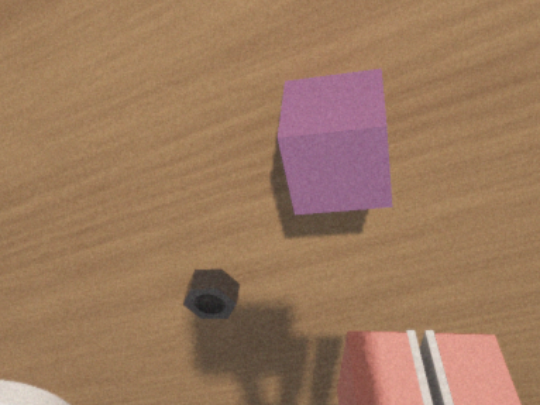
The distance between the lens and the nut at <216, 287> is 29.6 cm.
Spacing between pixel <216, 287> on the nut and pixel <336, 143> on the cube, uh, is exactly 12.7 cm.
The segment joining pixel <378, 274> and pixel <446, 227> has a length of 4.5 cm.
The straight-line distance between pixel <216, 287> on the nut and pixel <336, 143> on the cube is 12.7 cm.
